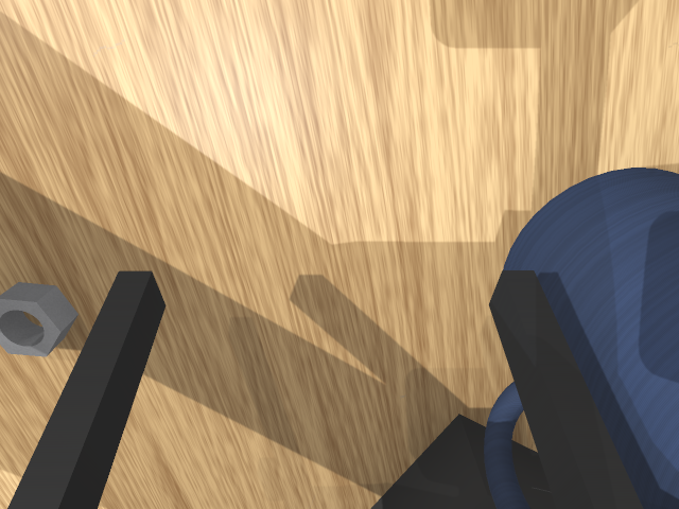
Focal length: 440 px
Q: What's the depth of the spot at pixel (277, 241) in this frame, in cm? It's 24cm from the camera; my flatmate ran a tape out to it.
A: 24cm
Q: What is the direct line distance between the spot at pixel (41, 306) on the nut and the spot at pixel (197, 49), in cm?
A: about 16cm
